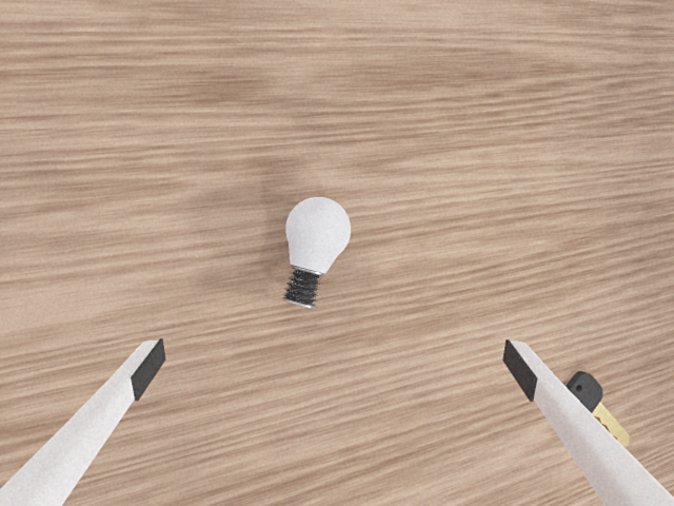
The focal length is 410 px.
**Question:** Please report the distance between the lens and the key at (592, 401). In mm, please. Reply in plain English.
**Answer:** The distance from the camera to the key at (592, 401) is 217 millimetres.

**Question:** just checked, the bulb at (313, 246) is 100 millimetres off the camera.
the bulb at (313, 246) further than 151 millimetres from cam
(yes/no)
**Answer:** No.

